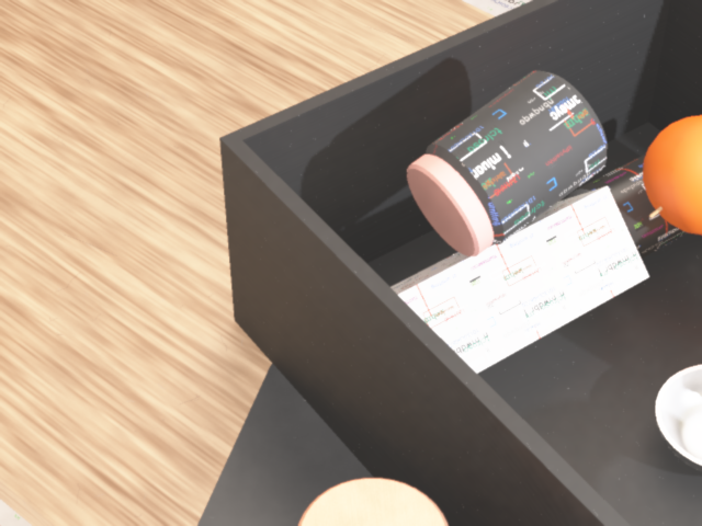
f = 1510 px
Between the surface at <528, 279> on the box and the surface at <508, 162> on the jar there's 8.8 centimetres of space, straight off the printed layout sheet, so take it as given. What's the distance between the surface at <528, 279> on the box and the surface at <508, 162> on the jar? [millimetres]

88 millimetres

